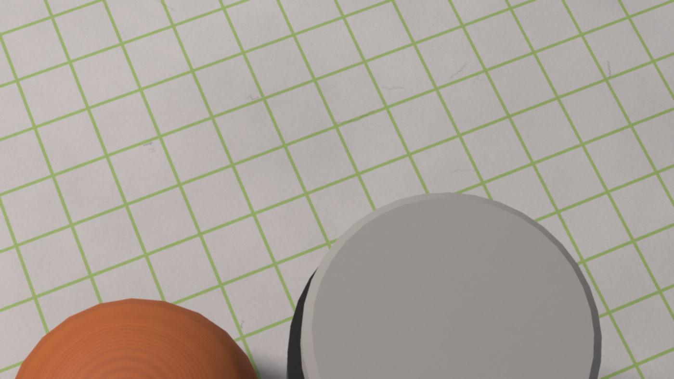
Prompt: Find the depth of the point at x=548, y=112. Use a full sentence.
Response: The z-distance from the camera to the point at x=548, y=112 is 42.2 cm.

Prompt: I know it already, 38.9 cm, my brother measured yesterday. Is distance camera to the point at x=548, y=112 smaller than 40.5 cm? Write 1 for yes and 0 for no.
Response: 1

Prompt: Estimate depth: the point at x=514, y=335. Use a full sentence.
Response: The camera is separated from the point at x=514, y=335 by 24.5 cm.

